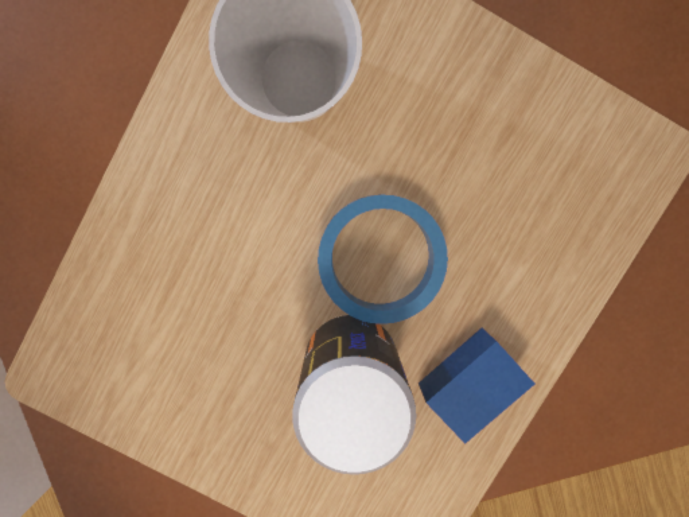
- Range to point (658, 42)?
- Around 0.37 m.
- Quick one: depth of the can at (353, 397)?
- Around 0.29 m.
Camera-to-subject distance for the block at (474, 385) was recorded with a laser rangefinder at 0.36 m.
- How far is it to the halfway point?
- 0.18 m.
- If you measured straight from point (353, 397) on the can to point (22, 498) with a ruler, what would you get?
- Around 0.64 m.
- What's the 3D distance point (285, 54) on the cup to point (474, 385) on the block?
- Around 0.28 m.
